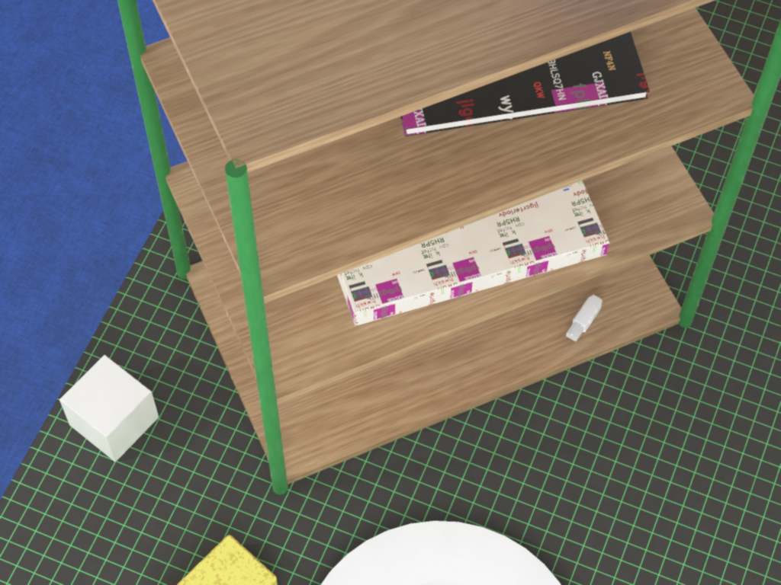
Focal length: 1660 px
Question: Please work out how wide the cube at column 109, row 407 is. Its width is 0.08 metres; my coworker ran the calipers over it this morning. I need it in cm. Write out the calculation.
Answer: Real span: about 8.0 cm (as stated)
Answer: 8.0 cm
